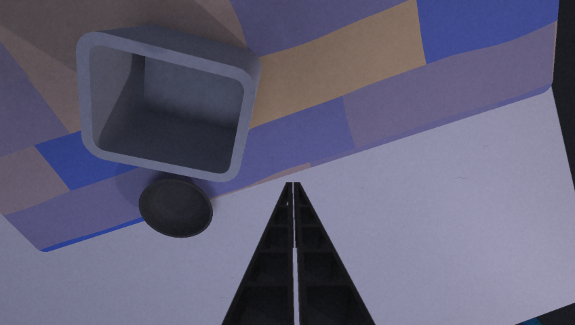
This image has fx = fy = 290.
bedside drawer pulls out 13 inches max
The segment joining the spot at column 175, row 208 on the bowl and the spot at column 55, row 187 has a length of 5 inches.
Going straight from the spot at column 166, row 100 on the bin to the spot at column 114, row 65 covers 3 inches.
